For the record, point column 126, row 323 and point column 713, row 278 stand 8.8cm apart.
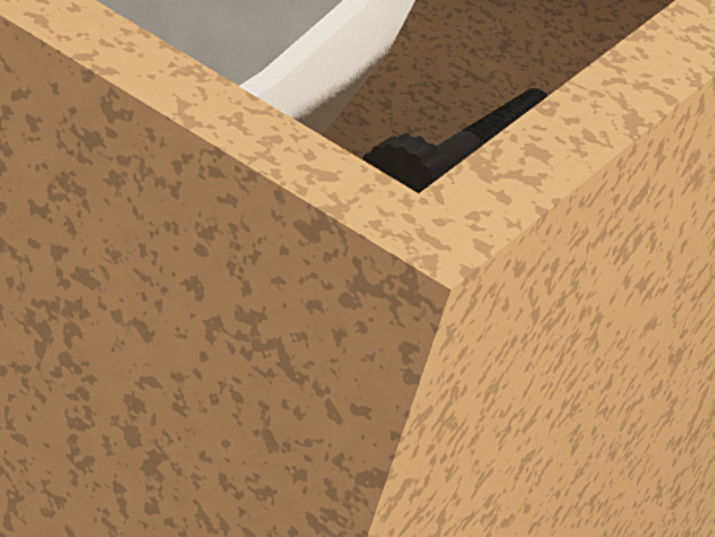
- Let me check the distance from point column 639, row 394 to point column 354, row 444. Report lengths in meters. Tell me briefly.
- It comes to 0.077m.
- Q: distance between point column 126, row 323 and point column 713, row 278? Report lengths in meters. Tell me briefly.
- The answer is 0.088m.
